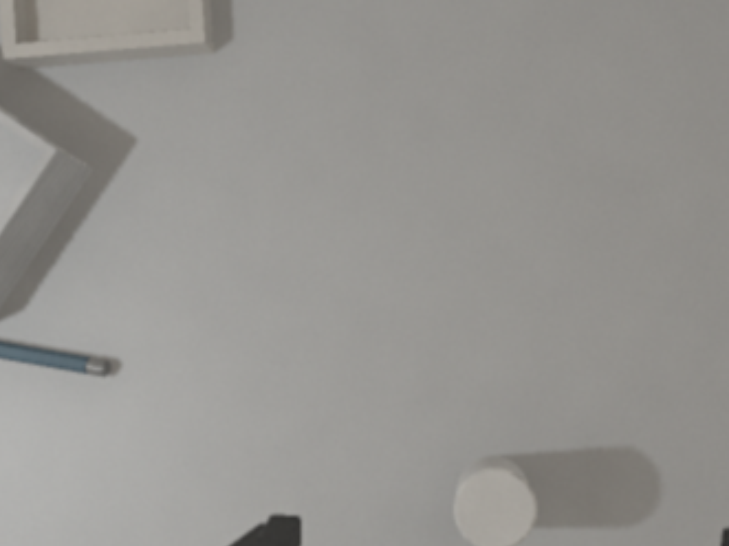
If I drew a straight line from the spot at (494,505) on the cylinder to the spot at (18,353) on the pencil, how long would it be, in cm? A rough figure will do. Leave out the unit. 24
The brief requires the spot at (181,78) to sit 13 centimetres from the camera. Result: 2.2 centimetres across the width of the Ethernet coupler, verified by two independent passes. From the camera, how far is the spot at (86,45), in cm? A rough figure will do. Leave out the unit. 43
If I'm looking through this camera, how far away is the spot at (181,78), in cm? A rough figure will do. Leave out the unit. 44
